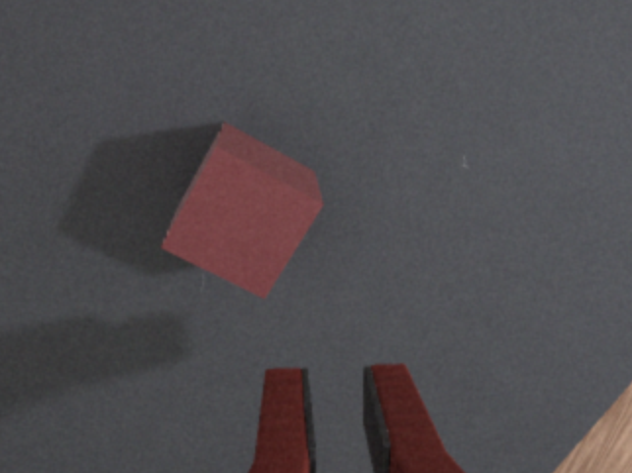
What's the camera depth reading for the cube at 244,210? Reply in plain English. Relative to the camera, the cube at 244,210 sits at a depth of 6.2 inches.
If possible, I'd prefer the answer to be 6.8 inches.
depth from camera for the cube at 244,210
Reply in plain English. The camera depth at the cube at 244,210 is 6.2 inches.
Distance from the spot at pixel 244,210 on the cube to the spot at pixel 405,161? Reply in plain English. The segment joining the spot at pixel 244,210 on the cube and the spot at pixel 405,161 has a length of 2.3 inches.
